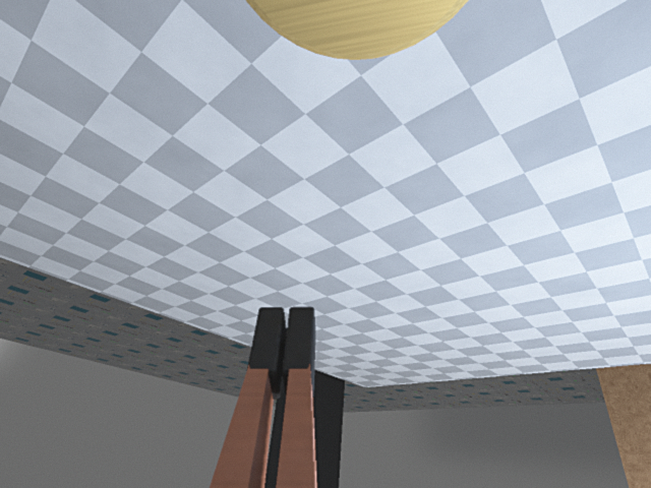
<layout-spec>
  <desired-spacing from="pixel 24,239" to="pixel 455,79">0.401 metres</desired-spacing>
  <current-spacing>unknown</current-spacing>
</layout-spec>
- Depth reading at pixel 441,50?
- 0.228 metres or so.
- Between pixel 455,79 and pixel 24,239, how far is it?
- They're about 0.525 metres apart.
